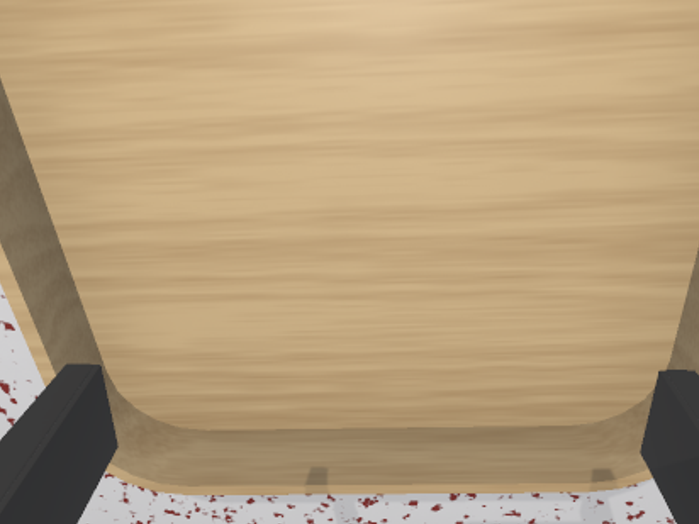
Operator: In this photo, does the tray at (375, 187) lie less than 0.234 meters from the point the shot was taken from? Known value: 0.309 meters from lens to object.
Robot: no
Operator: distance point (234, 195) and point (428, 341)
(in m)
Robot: 0.132 meters
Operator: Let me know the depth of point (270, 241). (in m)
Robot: 0.329 meters
